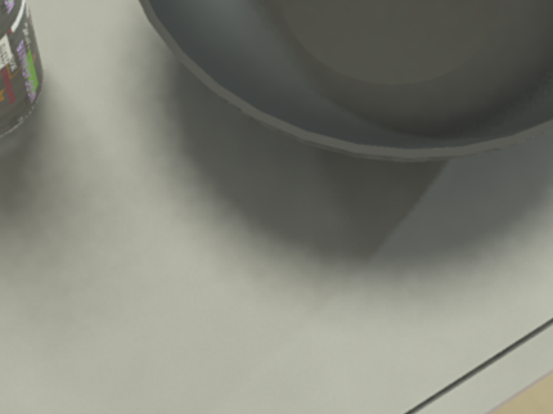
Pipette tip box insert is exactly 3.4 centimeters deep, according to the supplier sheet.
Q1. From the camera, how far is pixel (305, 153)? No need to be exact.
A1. 52 centimeters.

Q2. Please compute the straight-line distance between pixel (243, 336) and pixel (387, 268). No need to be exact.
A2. 5 centimeters.

